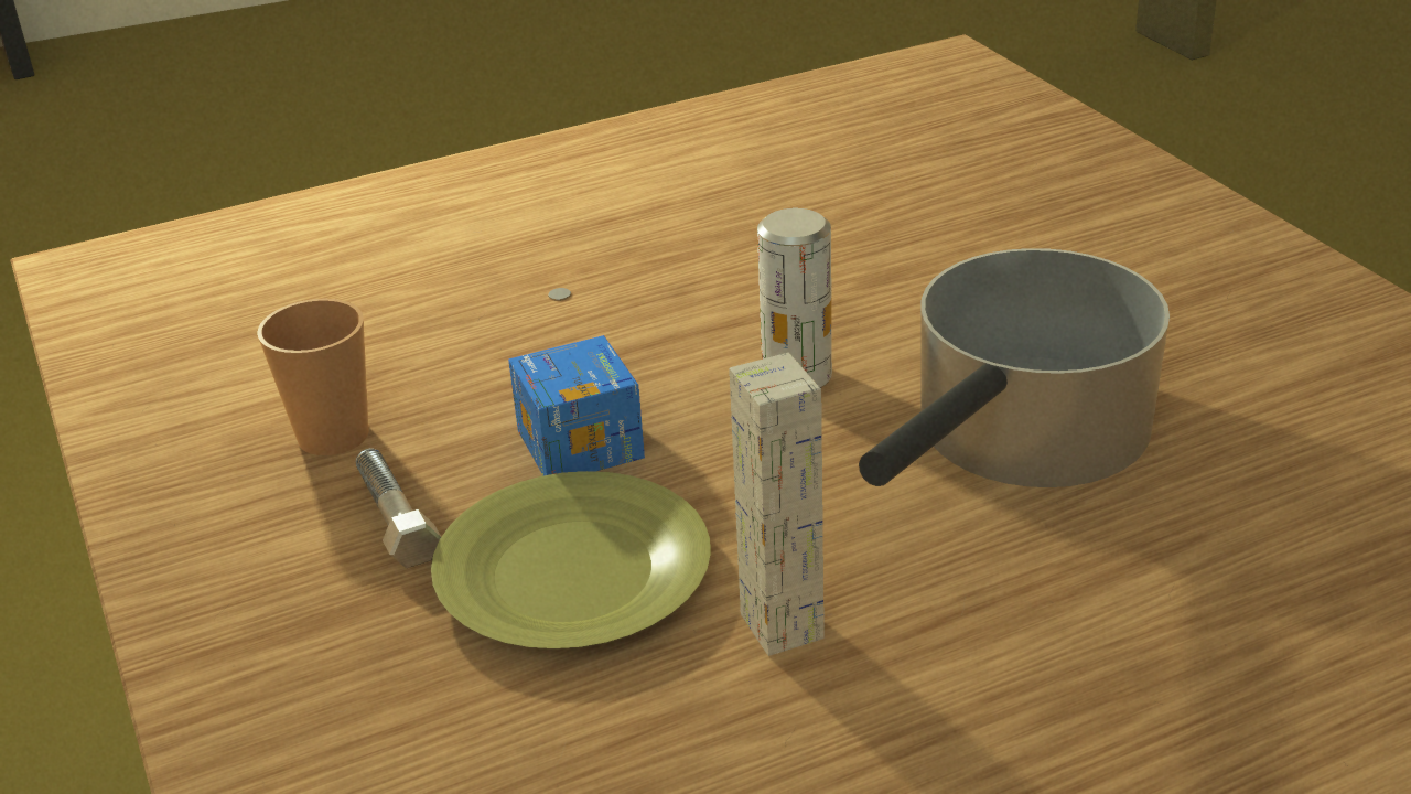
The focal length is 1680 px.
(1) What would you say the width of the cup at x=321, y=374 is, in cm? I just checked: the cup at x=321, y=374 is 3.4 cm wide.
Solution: 3.4
